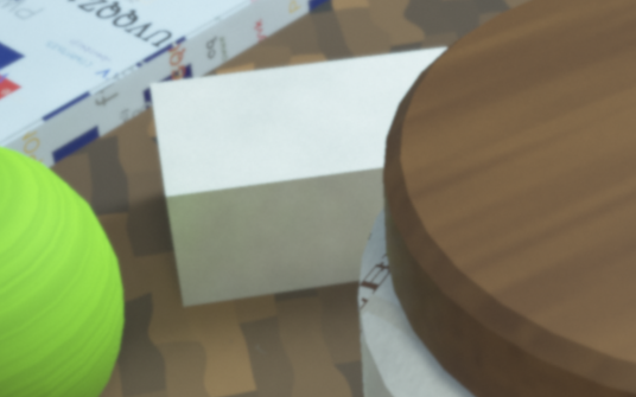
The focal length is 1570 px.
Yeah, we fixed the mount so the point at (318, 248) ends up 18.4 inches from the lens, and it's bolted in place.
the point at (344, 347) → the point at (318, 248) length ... 1.3 inches
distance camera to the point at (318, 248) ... 18.4 inches
